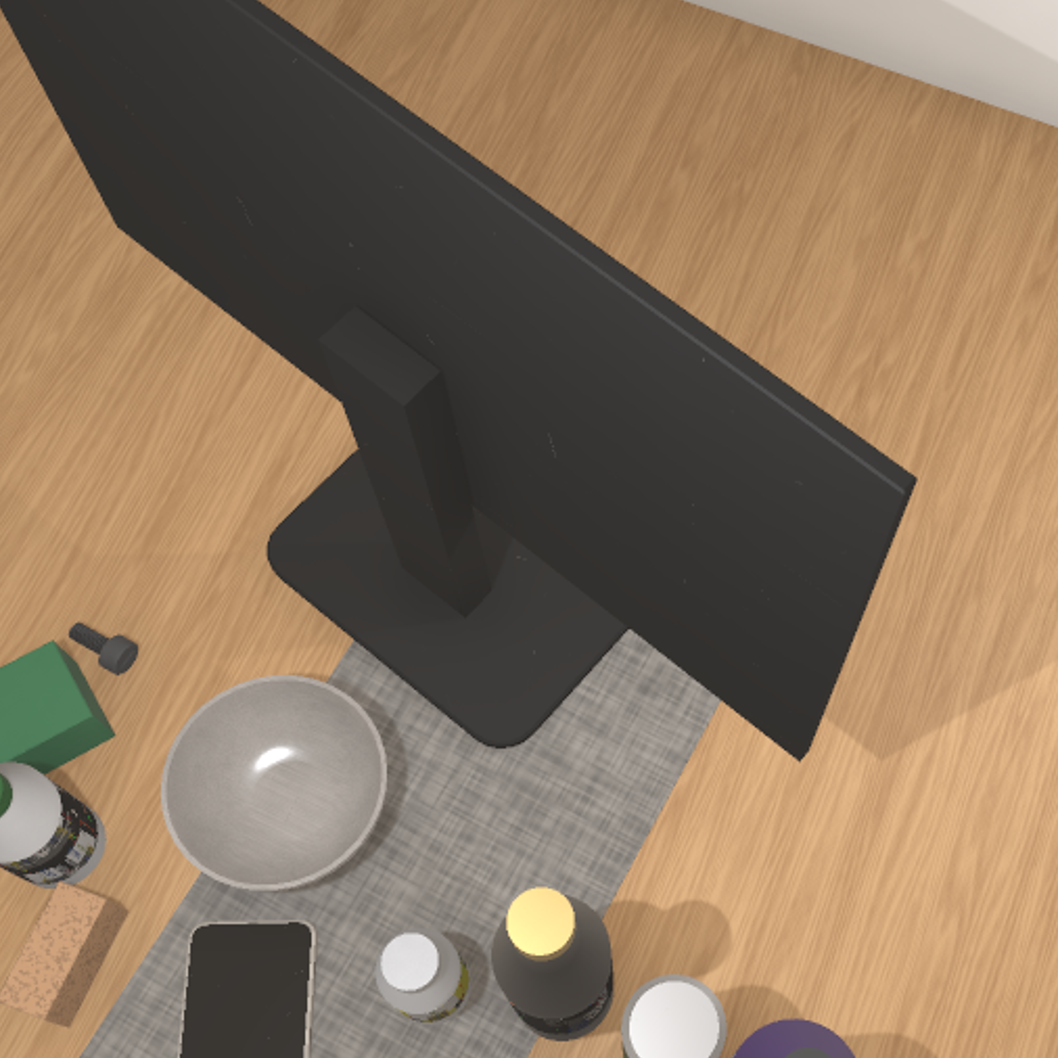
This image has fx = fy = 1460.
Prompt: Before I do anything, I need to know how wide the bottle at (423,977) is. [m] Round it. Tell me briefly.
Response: The bottle at (423,977): about 0.04 metres.

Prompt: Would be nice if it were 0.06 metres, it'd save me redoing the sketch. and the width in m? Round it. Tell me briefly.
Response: Close to 0.04 metres.

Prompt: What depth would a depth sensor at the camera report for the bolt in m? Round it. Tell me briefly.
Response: About 0.9 metres.

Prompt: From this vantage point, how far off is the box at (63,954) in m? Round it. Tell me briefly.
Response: 0.81 metres, roughly.

